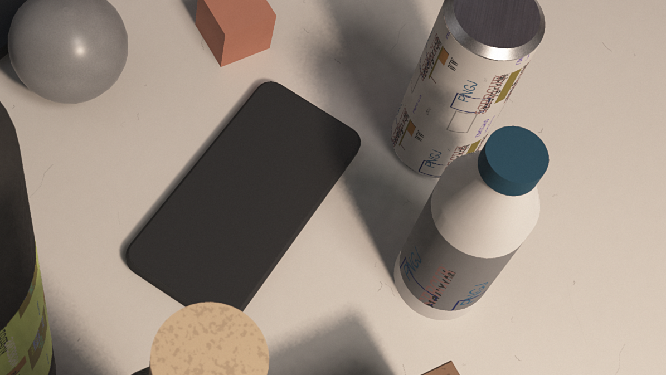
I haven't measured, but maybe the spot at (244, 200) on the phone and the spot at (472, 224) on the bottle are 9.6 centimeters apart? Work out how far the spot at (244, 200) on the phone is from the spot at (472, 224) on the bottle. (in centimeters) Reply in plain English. I get 15.3 centimeters.
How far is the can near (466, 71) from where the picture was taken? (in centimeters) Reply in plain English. 56.7 centimeters.
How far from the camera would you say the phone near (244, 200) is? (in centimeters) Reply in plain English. Close to 63.1 centimeters.
